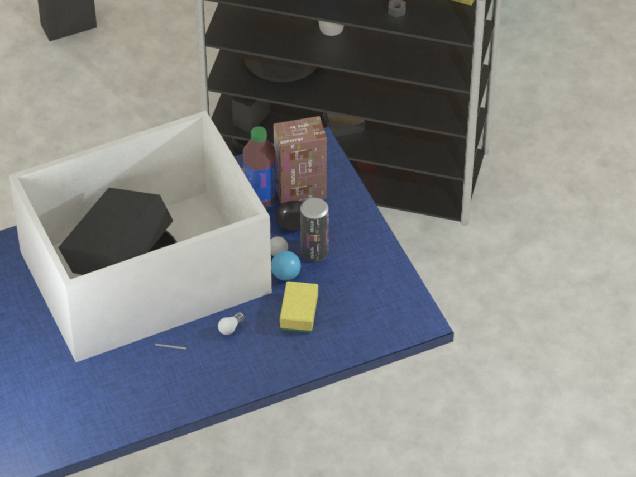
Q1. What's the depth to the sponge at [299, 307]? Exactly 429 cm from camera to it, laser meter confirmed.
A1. 429 cm.

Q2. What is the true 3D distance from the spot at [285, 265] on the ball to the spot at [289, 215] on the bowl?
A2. 18 cm.

